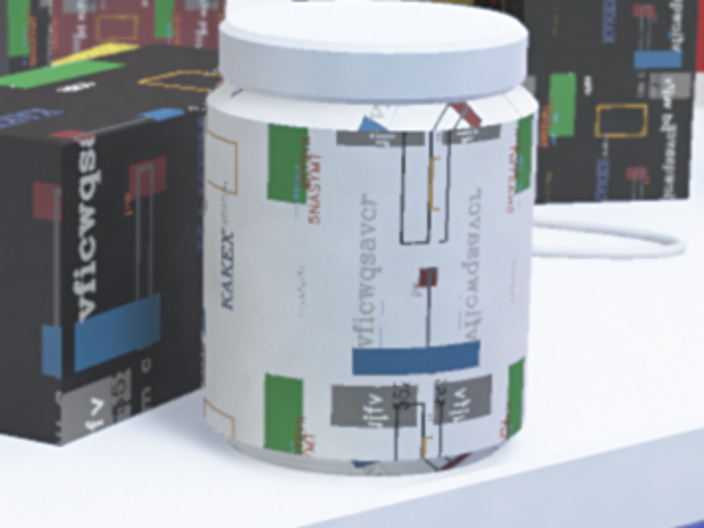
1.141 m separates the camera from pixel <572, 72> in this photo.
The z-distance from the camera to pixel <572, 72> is 1.141 m.
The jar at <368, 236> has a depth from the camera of 0.769 m.
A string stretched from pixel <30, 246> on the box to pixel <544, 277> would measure 0.278 m.
